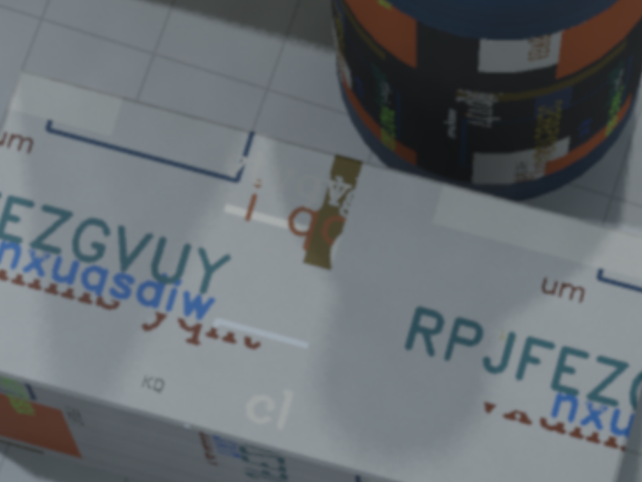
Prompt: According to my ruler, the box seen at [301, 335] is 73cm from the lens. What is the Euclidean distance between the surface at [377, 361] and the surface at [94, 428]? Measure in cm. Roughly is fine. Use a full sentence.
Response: A string stretched from the surface at [377, 361] to the surface at [94, 428] would measure 7cm.

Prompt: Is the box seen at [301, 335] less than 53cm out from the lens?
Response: No

